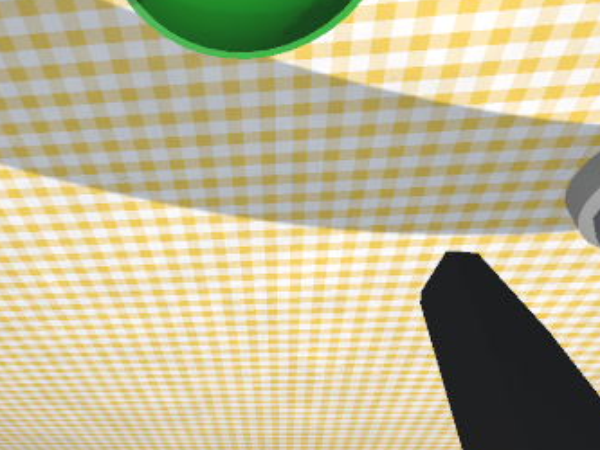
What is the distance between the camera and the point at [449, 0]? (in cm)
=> 22.9 cm or so.
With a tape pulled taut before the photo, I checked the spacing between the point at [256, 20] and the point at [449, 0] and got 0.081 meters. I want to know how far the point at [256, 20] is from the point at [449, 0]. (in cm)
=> It comes to 8.1 cm.
